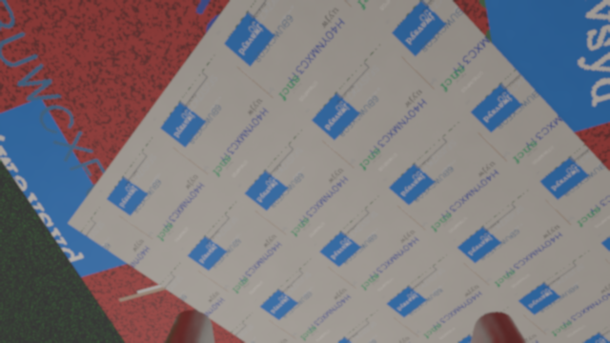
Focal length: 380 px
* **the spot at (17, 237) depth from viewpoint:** 45 in.
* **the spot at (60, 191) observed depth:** 8 in.
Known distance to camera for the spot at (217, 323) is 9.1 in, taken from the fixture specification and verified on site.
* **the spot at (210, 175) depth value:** 7.7 in.
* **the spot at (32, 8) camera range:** 6.6 in.
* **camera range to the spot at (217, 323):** 9.1 in.
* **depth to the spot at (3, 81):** 7.1 in.
